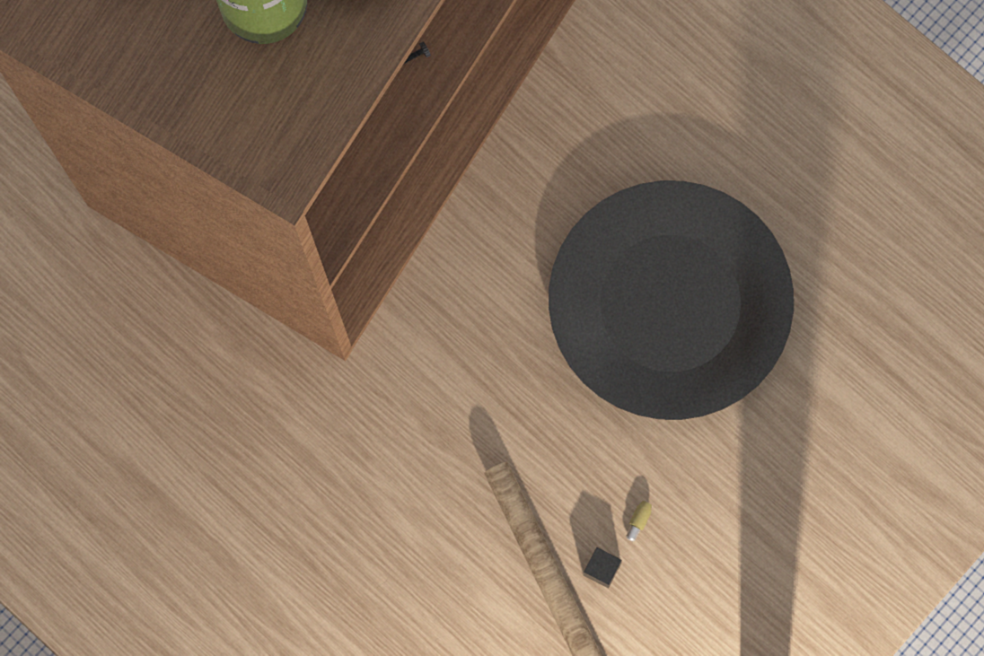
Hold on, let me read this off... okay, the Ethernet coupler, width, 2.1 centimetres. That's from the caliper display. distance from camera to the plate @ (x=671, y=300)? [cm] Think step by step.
Actual size: about 23.5 cm
Edges: (549, 300), (793, 300)
Size in pixels = 793 - 549 = 244 px
Focal length: about 2770 px
Distance = focal length * actual size / size in pixels = 2770 * 23.5 / 244 = 266.8 cm
